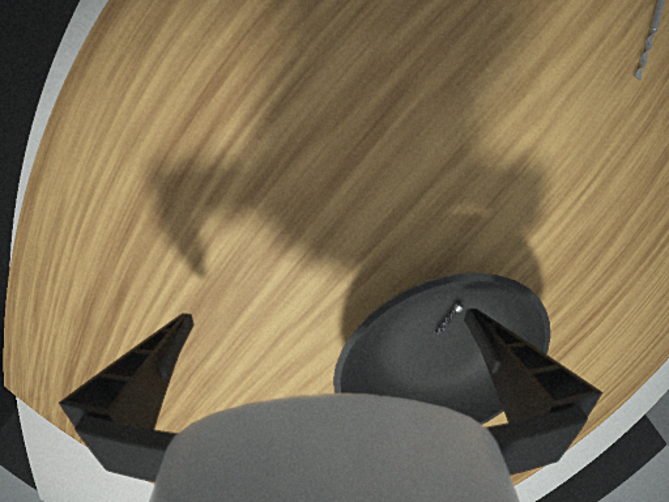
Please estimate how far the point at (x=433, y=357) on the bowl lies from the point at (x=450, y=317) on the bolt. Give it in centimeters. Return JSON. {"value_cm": 2.7}
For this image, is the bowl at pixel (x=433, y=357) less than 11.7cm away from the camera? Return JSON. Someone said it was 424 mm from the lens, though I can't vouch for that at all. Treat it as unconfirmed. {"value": false}
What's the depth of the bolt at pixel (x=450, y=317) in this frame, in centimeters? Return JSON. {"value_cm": 14.8}
